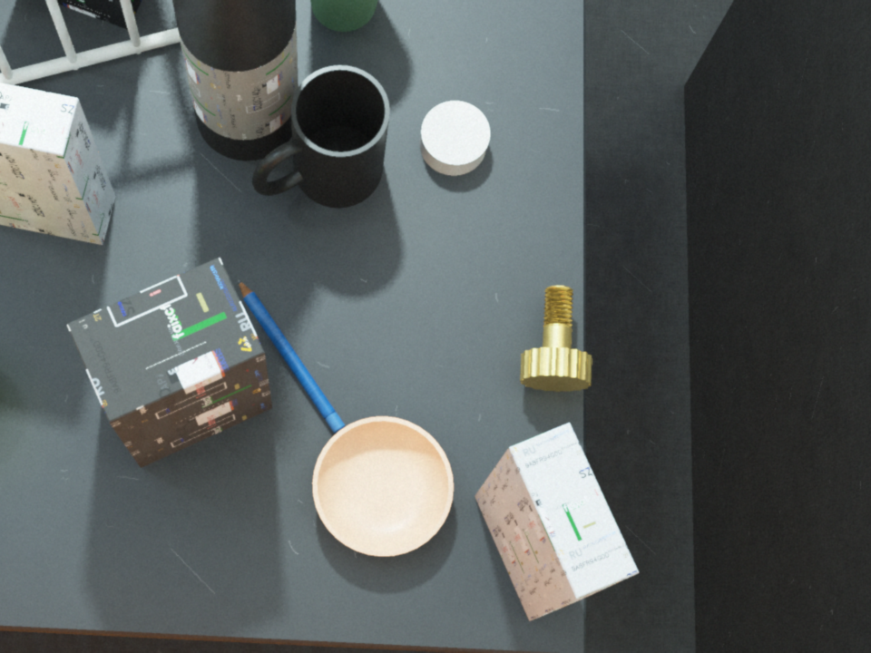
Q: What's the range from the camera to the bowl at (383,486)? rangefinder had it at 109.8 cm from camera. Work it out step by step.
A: Distance = 109.8 cm (your figure)
No estimate is needed, so the answer is 109.8 cm.
